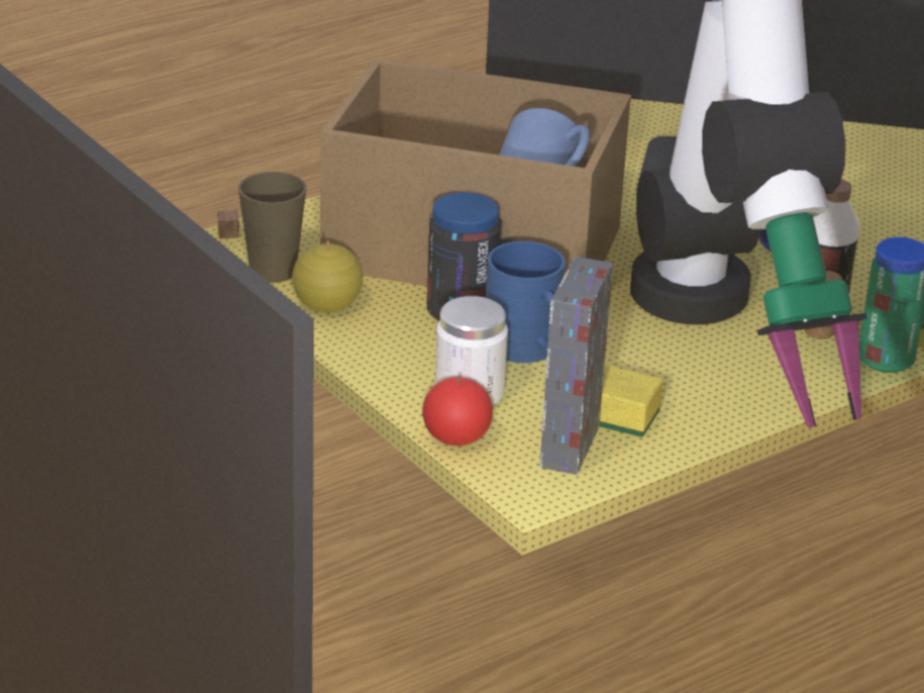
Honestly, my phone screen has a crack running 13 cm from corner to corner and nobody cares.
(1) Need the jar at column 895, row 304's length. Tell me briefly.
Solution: Somewhere around 14 cm.
